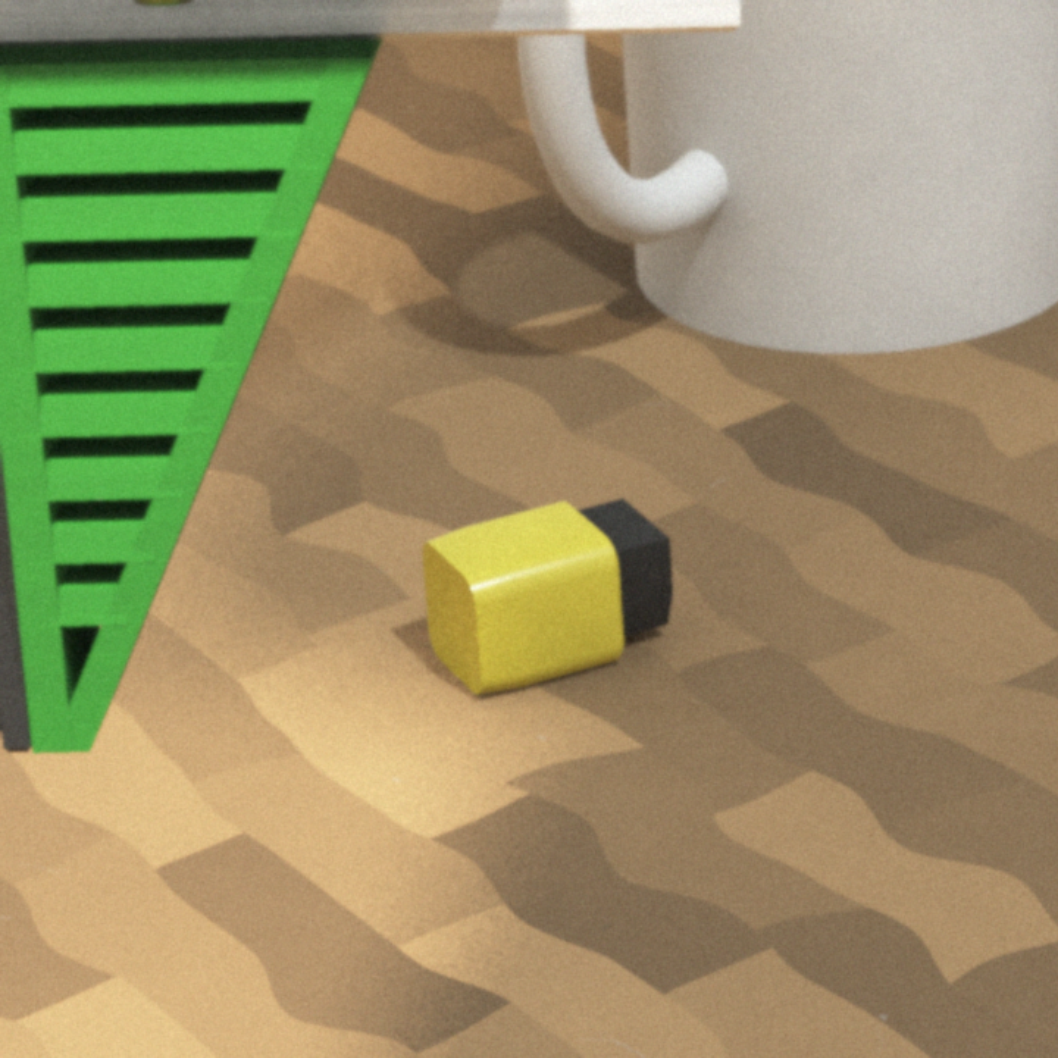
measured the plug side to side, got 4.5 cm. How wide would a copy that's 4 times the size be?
18 cm.
